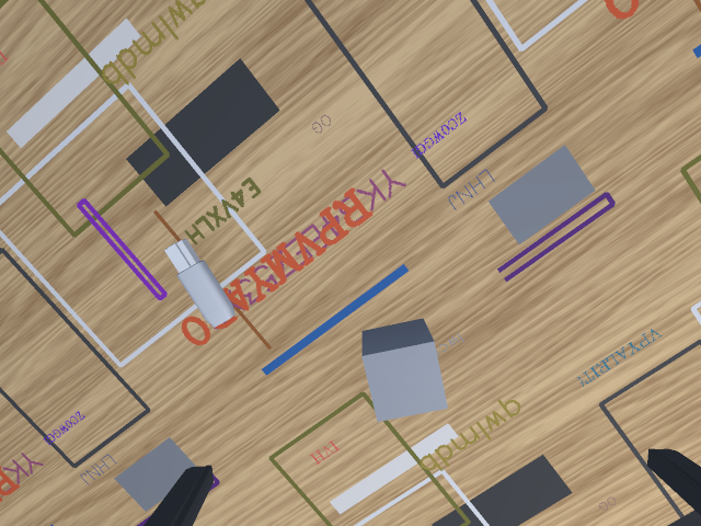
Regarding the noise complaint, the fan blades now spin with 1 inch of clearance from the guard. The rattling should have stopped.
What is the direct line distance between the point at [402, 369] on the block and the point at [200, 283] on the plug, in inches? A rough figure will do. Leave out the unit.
5
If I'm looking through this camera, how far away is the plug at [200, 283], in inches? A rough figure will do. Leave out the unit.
9
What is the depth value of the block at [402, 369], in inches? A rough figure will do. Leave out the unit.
8
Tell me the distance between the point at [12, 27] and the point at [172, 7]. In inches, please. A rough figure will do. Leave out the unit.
3
